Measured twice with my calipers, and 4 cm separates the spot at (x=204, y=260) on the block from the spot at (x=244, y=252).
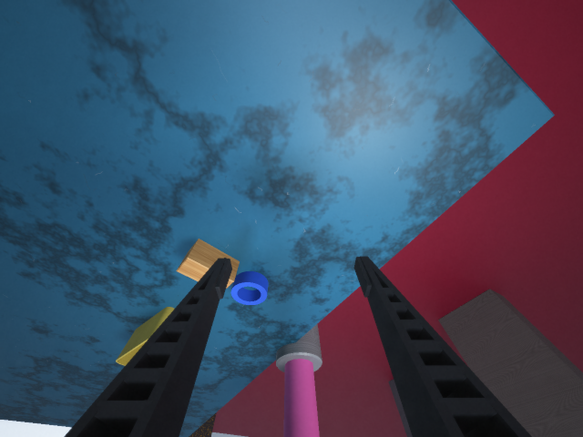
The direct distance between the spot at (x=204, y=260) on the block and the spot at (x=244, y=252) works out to 4 cm.
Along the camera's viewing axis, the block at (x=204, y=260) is 18.8 cm out.
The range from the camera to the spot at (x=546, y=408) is 83.5 cm.
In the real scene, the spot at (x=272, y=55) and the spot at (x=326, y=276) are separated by 20.5 cm, point to point.
